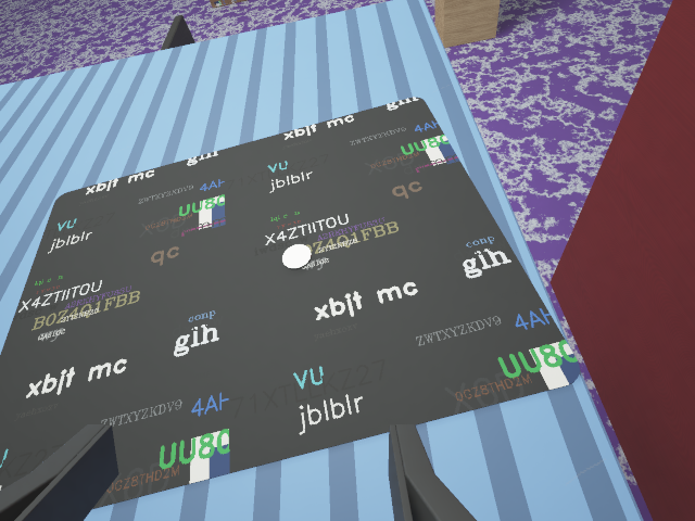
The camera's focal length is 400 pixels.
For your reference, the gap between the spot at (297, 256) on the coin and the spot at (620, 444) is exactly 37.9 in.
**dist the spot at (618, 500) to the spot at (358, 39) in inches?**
The straight-line distance between the spot at (618, 500) and the spot at (358, 39) is 19.3 in.

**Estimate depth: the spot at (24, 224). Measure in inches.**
The camera sees the spot at (24, 224) at a depth of 15 in.

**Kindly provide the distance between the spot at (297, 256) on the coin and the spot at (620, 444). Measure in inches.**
The direct distance between the spot at (297, 256) on the coin and the spot at (620, 444) works out to 37.9 in.

